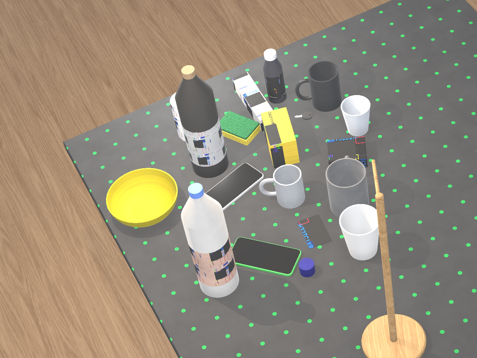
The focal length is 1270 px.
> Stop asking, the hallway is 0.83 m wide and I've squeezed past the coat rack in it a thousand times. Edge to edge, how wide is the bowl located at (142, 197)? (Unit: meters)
The true width of the bowl located at (142, 197) is 0.17 m.
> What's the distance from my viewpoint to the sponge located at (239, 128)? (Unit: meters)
The scene depth at the sponge located at (239, 128) is 3.09 m.
